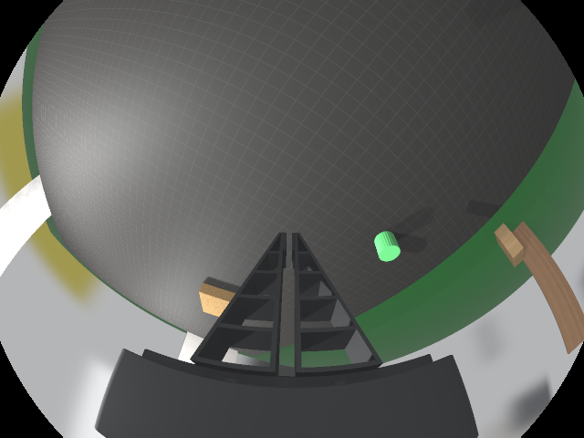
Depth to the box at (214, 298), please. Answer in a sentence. The box at (214, 298) is at a depth of 36.1 cm.
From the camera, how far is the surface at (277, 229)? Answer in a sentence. The range from the camera to the surface at (277, 229) is 26.6 cm.
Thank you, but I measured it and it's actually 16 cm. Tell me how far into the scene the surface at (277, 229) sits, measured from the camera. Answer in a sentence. The z-distance from the camera to the surface at (277, 229) is 16 cm.
